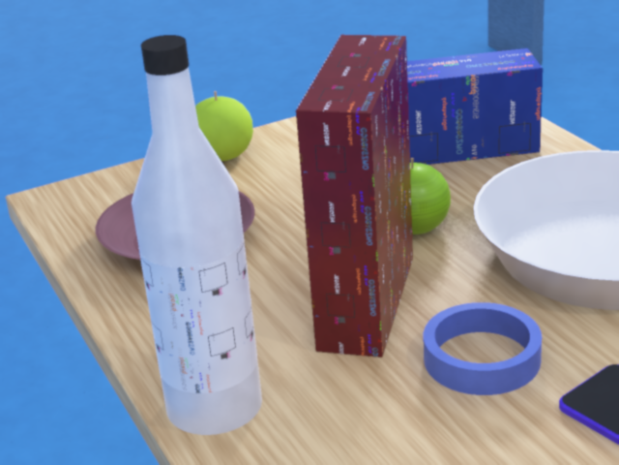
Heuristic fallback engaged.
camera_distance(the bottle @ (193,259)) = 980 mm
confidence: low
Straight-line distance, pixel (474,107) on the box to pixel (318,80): 360 mm.
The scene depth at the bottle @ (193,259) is 801 mm.
